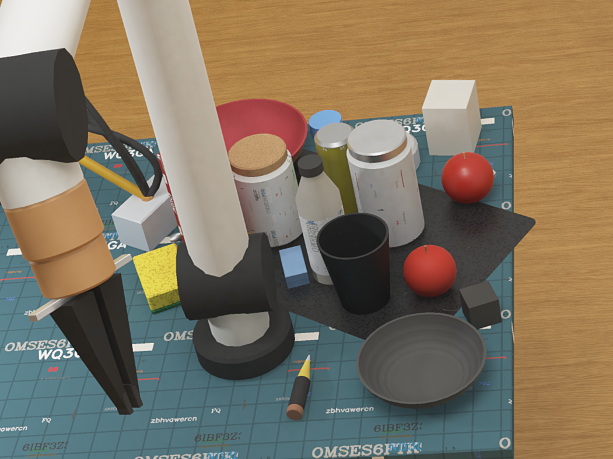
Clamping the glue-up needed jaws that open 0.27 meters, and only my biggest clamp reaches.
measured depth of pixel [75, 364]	1.97 meters
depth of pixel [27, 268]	2.14 meters
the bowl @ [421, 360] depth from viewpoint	1.86 meters
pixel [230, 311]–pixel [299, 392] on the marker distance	0.12 meters
